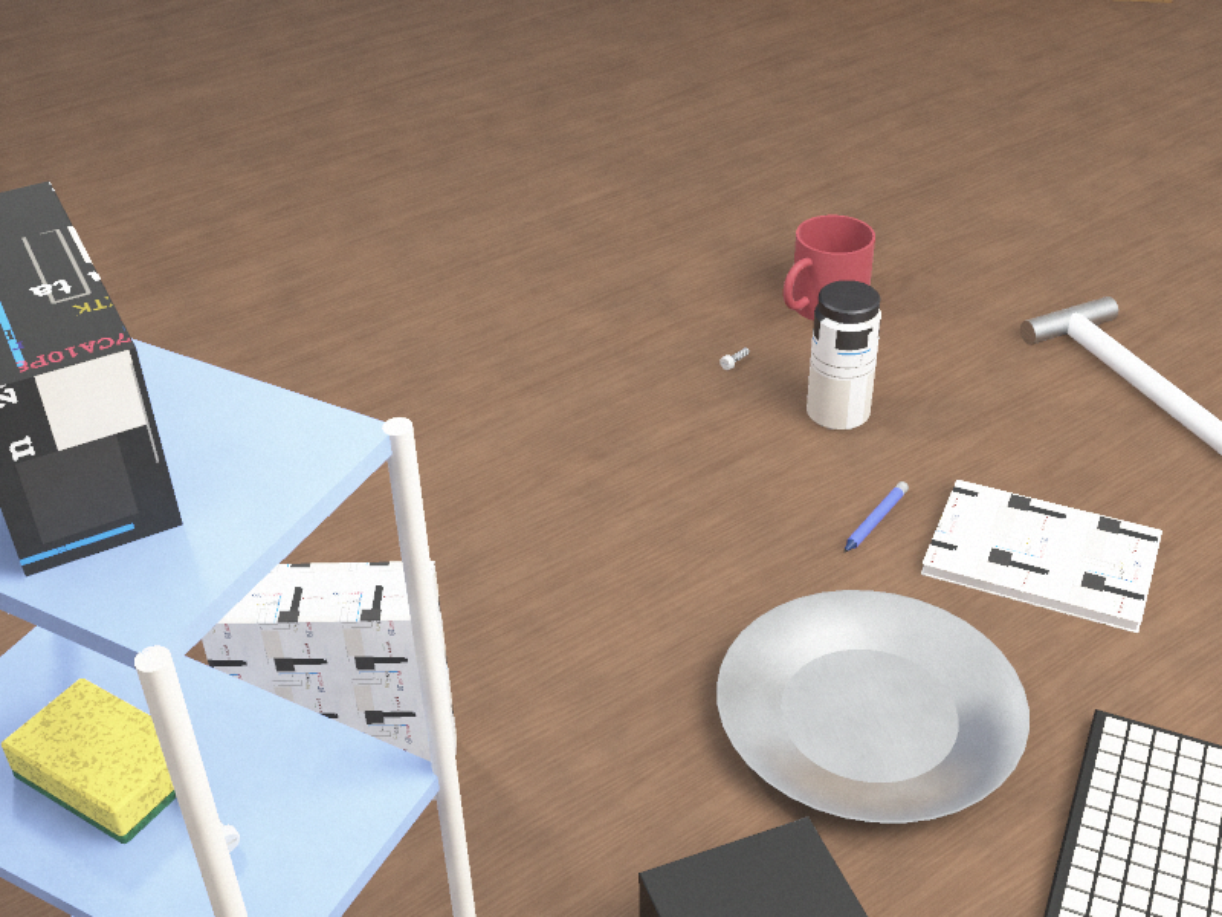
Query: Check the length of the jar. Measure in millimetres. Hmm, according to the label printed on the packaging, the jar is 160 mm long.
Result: 160 mm
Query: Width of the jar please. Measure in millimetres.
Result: 67 mm
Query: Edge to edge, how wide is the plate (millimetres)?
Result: 262 mm
